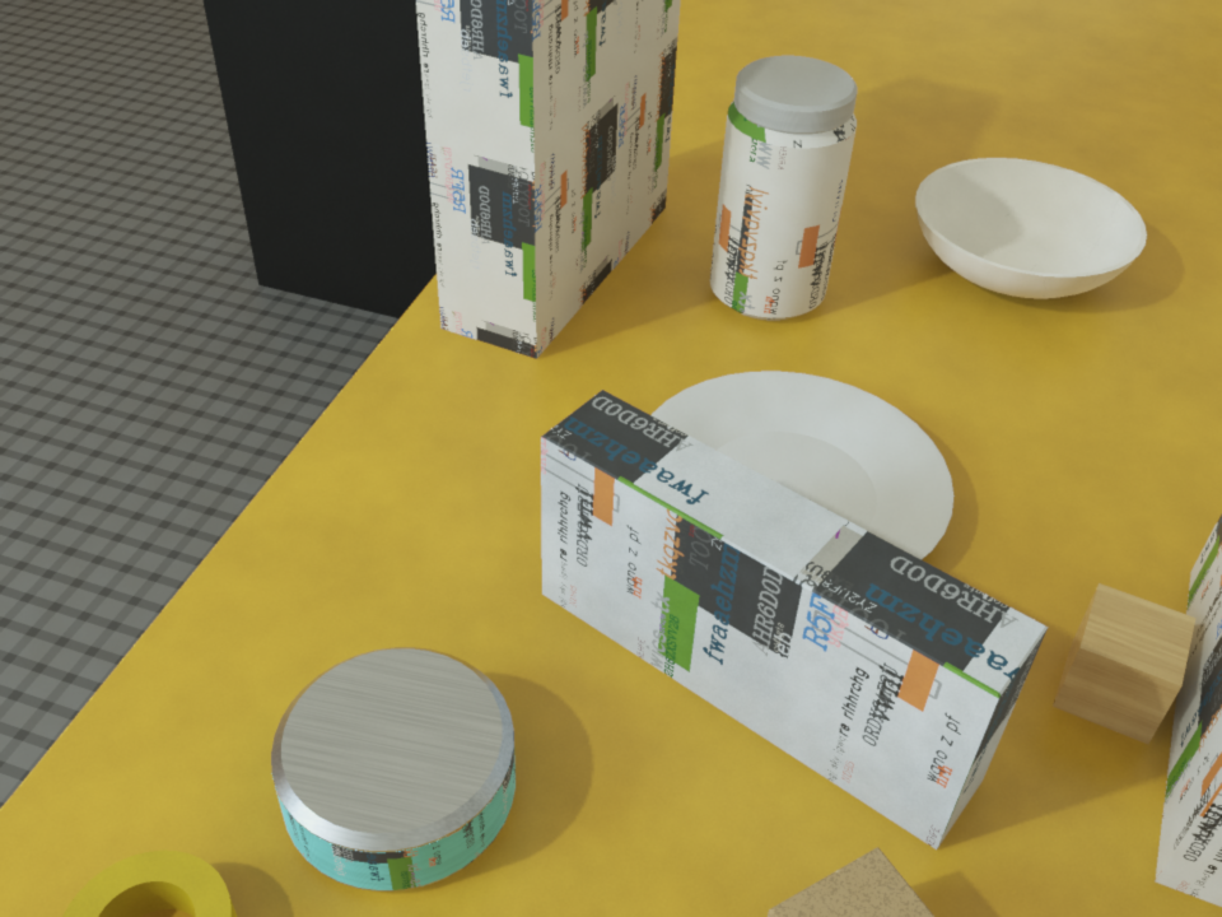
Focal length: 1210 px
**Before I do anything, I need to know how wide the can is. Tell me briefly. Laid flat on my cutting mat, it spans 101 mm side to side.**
101 mm

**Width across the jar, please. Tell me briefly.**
77 mm

